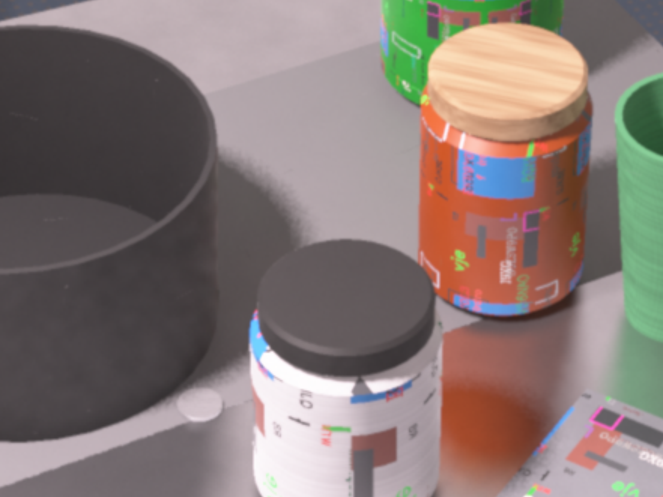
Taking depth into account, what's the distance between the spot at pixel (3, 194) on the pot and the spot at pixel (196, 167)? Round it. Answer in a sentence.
The 3D distance between the spot at pixel (3, 194) on the pot and the spot at pixel (196, 167) comes to 0.1 metres.

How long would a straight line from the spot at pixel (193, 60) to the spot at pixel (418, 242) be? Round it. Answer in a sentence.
Going straight from the spot at pixel (193, 60) to the spot at pixel (418, 242) covers 0.2 metres.

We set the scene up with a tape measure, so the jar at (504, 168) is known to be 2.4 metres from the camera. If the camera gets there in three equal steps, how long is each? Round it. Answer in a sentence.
That would be 0.8 metres.

